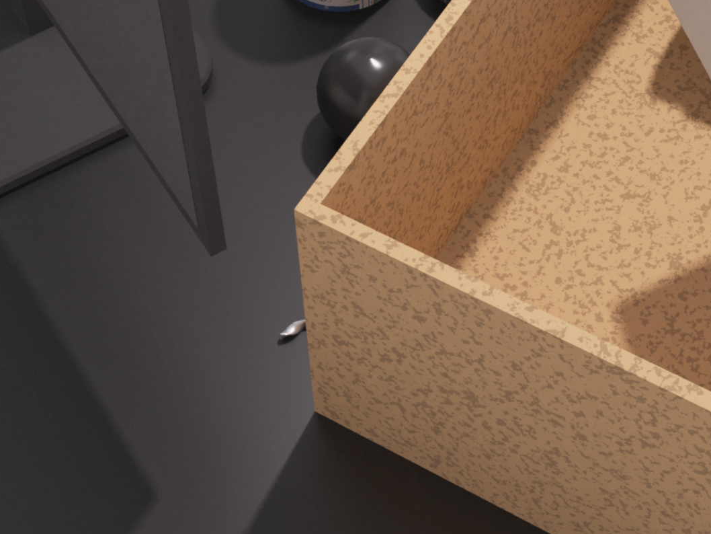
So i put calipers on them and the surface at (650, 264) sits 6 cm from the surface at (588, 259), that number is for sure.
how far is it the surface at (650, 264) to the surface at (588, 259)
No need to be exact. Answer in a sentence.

Measured in 3D, the distance from the surface at (650, 264) to the surface at (588, 259) is 6 cm.

